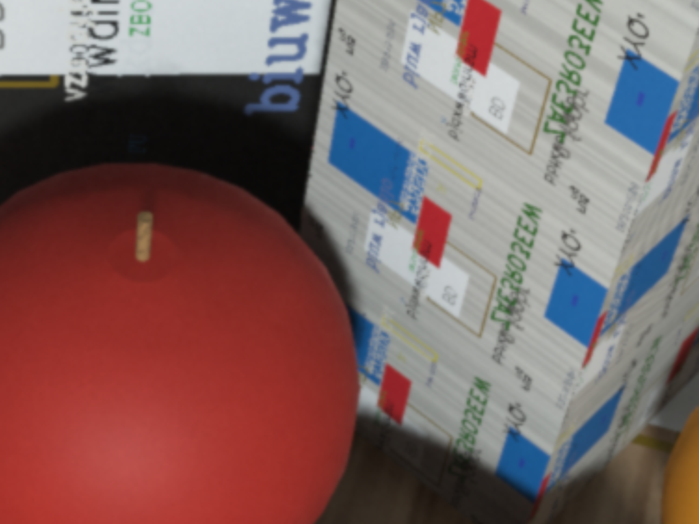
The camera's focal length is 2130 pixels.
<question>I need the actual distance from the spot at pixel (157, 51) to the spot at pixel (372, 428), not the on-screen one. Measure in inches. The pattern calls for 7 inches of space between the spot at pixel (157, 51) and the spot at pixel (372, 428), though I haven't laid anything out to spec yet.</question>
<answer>Close to 3.5 inches.</answer>
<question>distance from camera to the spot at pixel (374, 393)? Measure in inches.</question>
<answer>The camera is 16.9 inches from the spot at pixel (374, 393).</answer>
